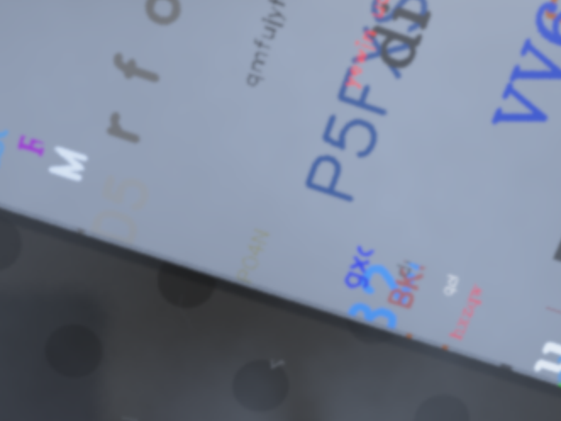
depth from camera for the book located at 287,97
10.1 centimetres
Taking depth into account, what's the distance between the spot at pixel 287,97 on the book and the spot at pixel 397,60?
1.7 centimetres
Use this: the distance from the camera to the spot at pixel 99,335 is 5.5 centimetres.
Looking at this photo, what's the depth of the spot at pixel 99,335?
5.5 centimetres
